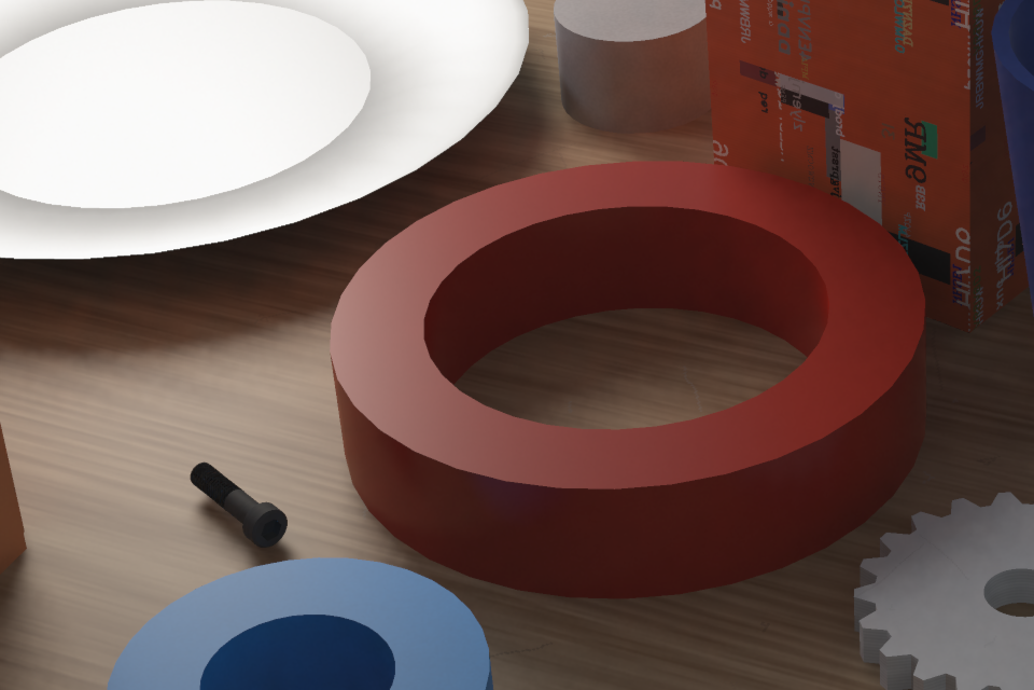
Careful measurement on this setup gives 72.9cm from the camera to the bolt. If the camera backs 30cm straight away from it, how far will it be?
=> 102.9cm.
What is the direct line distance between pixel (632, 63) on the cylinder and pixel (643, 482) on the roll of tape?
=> 22cm.
